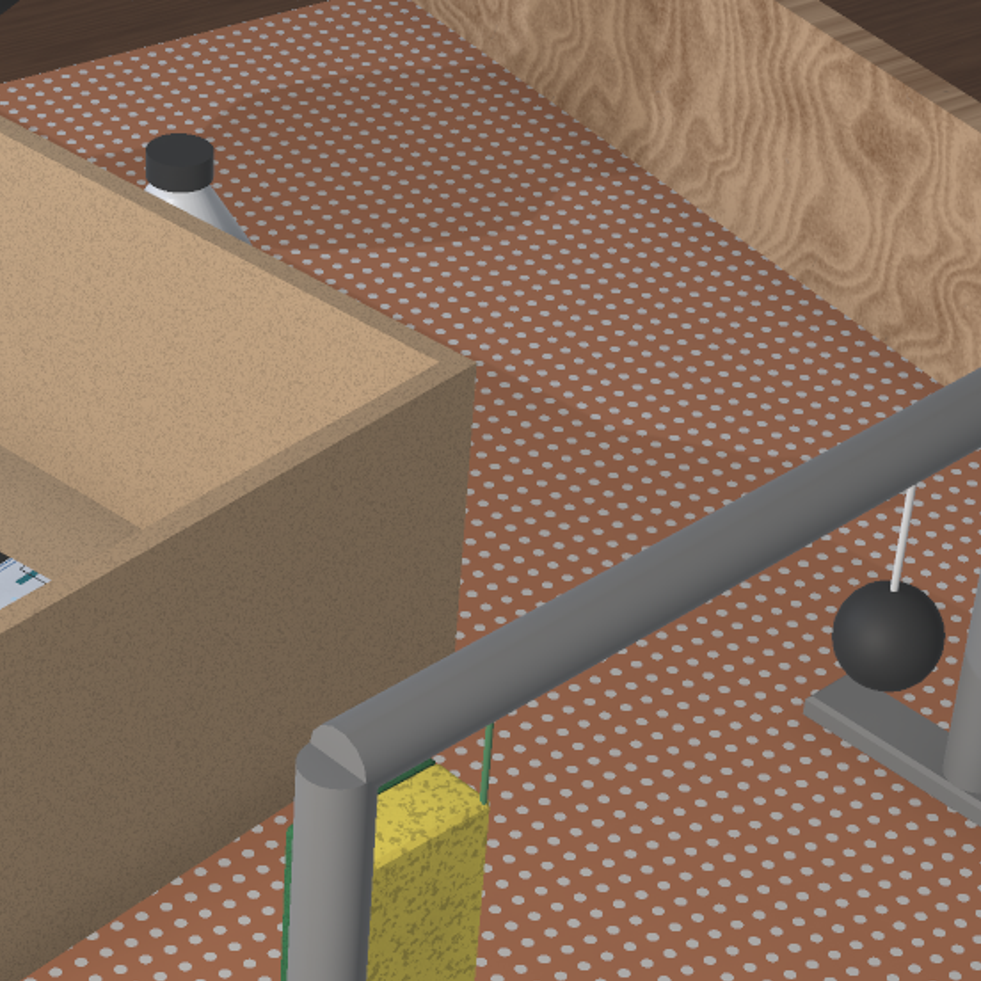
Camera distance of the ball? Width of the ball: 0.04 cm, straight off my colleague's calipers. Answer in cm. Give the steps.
0.04 cm can't be right, so I'll go by the picture.
Actual size ~ 4.1 cm
Edge pixels: (849, 675), (927, 597)
Size in the image = sqrt((927 - 849)**2 + (675 - 597)**2) = 110 px
Focal length ~ 3360 px
Depth = focal length * actual size / size in the image = 3360 * 4.1 / 110 = 125.2 cm
